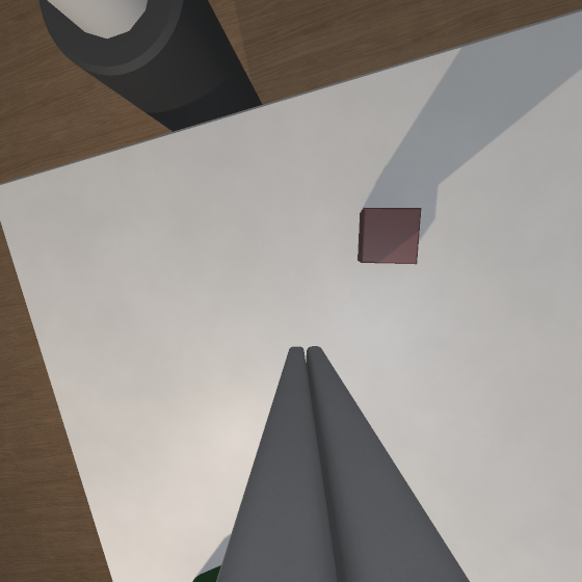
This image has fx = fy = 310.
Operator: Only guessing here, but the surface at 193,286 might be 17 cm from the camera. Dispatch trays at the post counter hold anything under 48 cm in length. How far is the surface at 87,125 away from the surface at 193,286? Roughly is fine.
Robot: Approx. 95 cm
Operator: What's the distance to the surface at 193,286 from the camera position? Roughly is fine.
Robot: Approx. 21 cm
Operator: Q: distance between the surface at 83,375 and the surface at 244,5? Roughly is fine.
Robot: Approx. 94 cm
